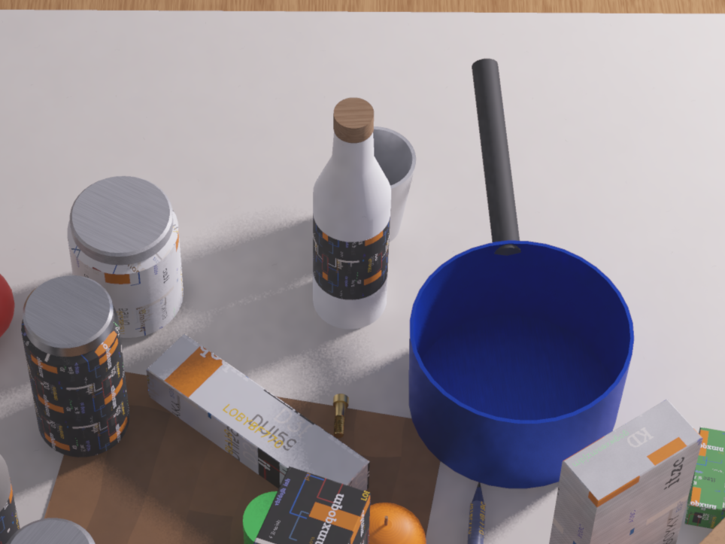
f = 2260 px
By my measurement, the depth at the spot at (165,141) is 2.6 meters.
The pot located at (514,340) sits 2.4 meters from the camera.
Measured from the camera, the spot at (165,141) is 2.6 meters away.
